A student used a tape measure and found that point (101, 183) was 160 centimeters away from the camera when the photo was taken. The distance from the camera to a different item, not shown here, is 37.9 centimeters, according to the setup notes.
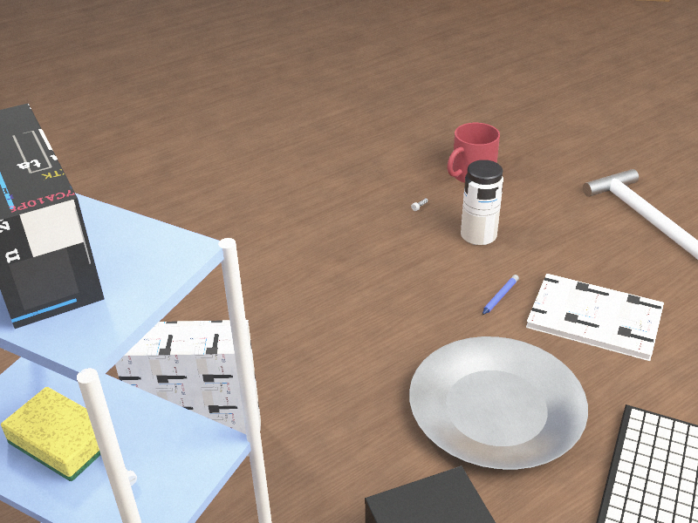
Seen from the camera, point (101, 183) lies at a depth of 160 centimeters.
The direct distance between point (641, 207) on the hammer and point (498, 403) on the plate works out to 53.7 centimeters.
